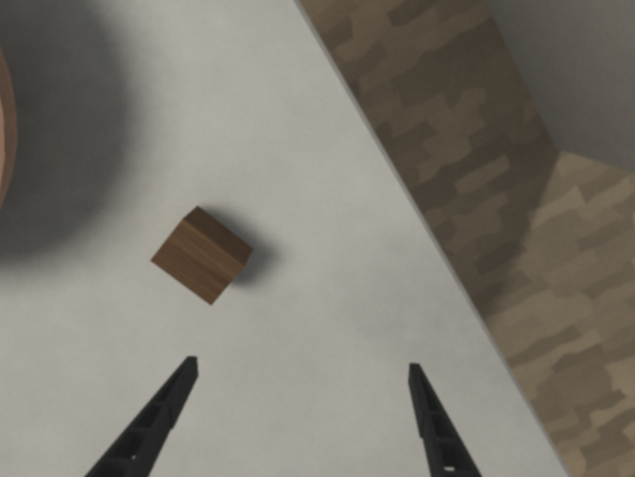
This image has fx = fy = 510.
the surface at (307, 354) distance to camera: 26.8 centimetres
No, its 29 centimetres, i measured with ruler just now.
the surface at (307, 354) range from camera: 29 centimetres
